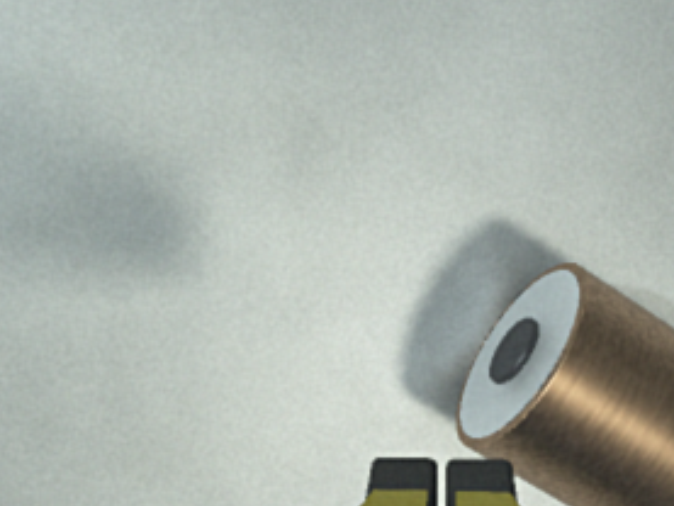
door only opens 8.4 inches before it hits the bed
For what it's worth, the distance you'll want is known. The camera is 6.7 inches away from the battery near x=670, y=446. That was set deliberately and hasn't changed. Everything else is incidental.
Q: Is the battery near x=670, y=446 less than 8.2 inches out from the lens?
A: Yes
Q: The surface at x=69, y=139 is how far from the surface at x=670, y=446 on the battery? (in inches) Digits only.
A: 3.9
